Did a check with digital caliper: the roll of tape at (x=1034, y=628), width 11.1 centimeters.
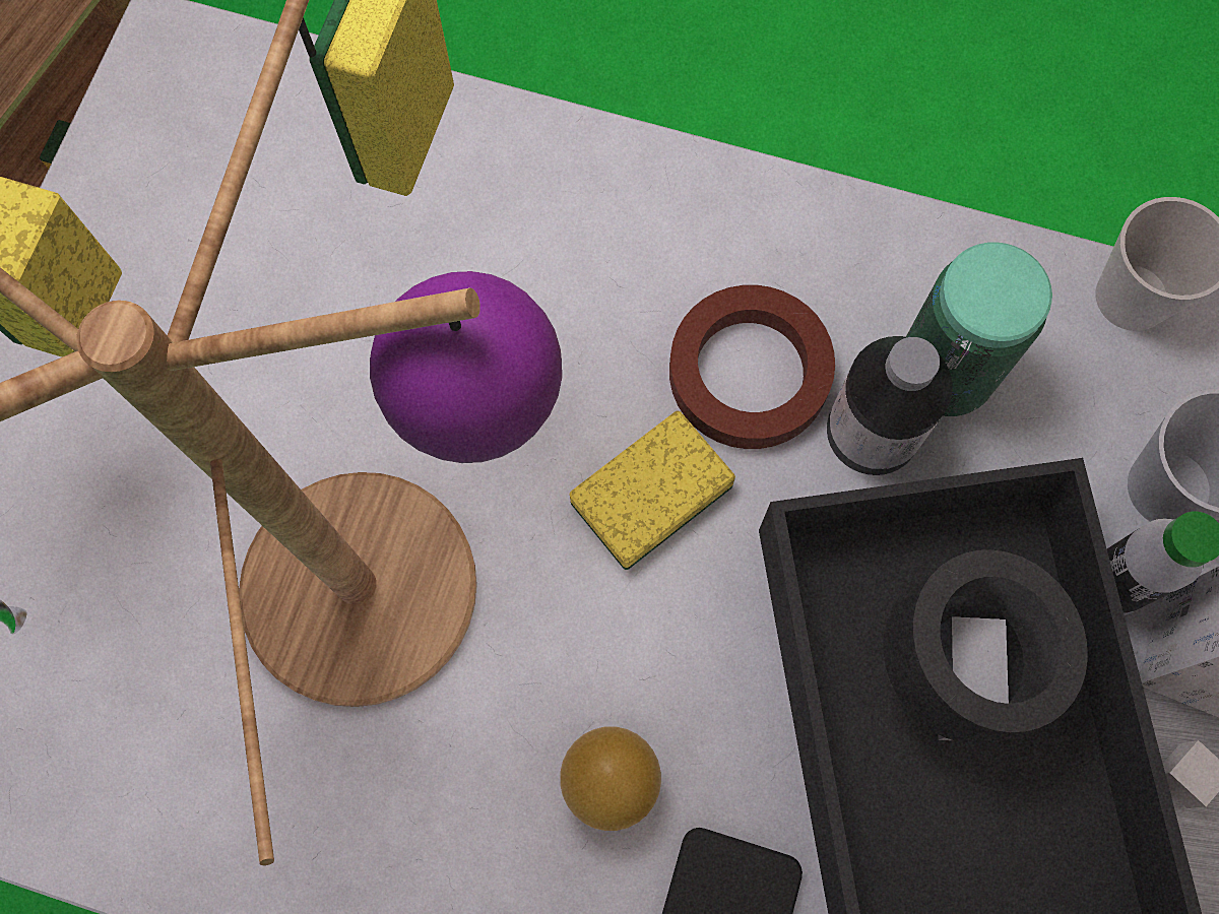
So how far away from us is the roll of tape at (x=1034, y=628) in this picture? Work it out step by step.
Physical span = 11.1 cm (from the question)
Opposite edges: (895, 693), (1073, 604)
Span in pixels = √((1073 - 895)² + (693 - 604)²) = 199 px
Focal length ≈ 1310 px
Depth = focal length × physical span / span in pixels = 1310 × 11.1 / 199 = 73.1 cm
